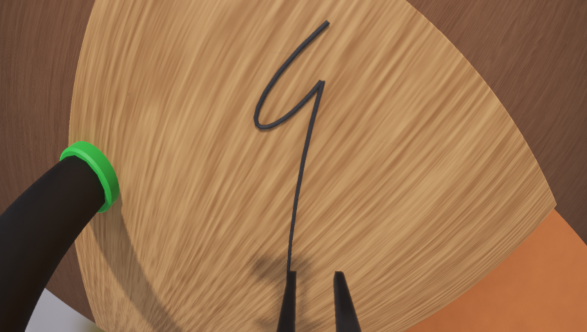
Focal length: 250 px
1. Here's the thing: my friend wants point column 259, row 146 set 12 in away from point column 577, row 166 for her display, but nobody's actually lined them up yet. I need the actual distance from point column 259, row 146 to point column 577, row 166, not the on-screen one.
86.4 in.
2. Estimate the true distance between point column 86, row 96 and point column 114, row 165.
3.3 in.
